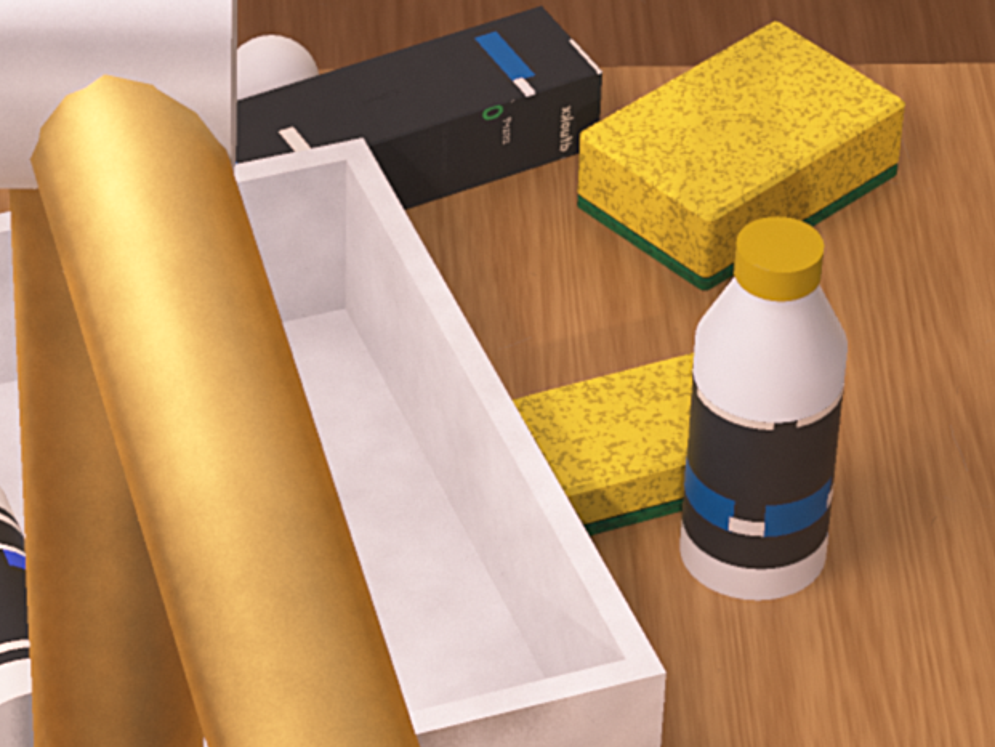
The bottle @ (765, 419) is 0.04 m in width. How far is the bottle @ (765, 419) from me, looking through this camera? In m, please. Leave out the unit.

1.26

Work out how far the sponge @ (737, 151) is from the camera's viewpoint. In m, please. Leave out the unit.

1.41

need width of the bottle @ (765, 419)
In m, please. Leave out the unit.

0.04

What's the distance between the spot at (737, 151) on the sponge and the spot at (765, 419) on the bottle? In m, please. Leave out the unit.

0.17

